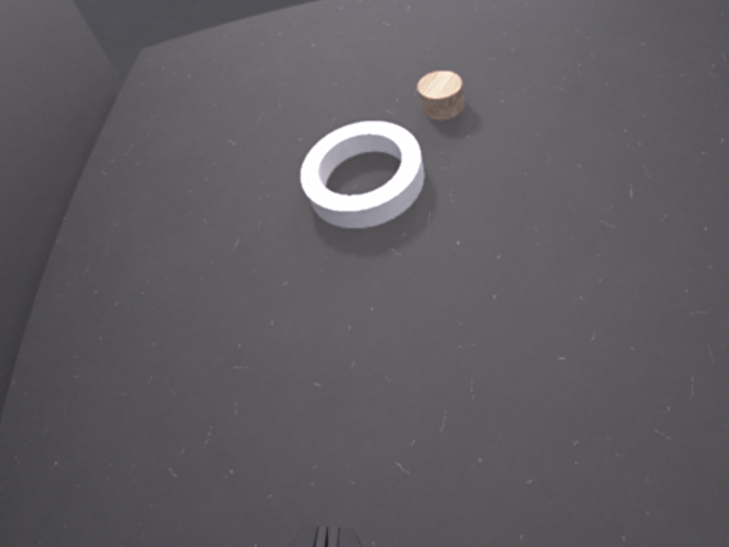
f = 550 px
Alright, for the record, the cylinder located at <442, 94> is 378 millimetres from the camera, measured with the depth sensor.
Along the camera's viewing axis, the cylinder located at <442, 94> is 378 millimetres out.
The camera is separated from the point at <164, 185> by 428 millimetres.
